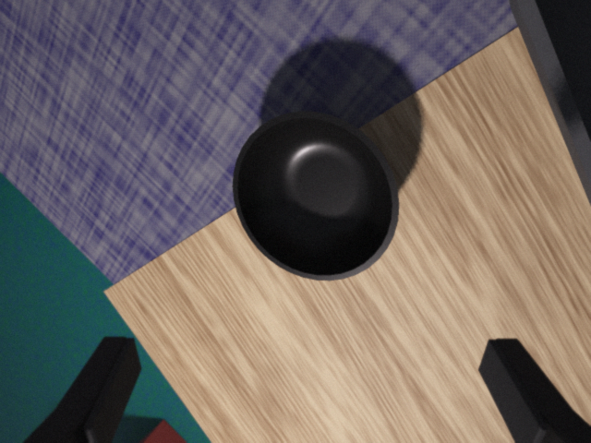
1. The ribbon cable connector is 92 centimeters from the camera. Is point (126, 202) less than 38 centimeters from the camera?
Yes.
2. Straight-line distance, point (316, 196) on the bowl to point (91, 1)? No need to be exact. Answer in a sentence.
Measured in 3D, the distance from point (316, 196) on the bowl to point (91, 1) is 17 centimeters.
